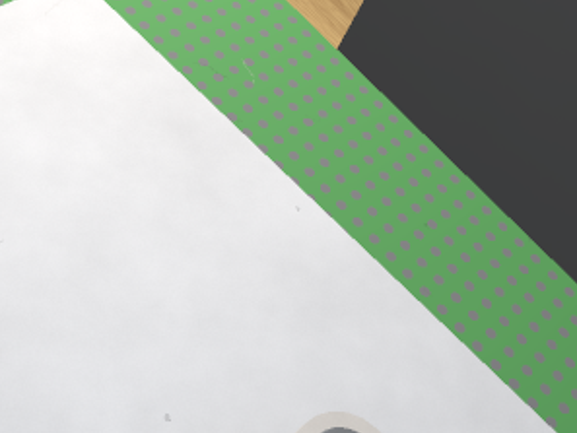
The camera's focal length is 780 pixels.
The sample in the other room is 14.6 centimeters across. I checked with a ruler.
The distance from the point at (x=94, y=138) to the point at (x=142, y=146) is 2.1 centimeters.
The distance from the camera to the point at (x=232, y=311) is 31.2 centimeters.
